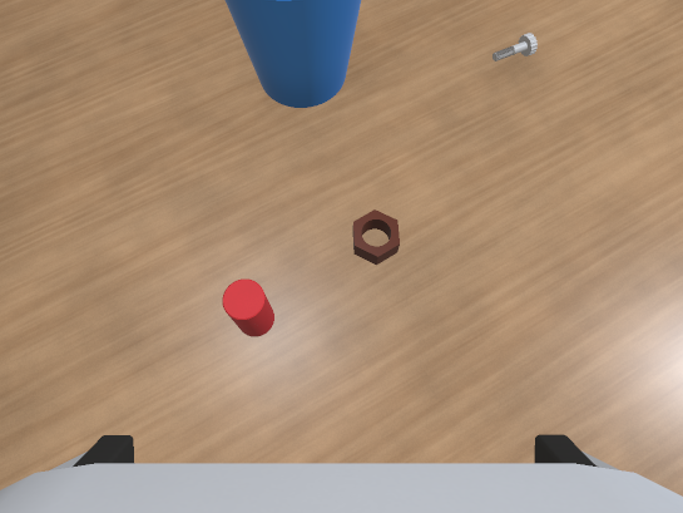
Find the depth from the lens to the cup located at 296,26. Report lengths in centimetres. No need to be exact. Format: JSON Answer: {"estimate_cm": 25}
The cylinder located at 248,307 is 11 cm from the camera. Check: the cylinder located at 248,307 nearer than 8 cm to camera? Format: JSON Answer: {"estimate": false}
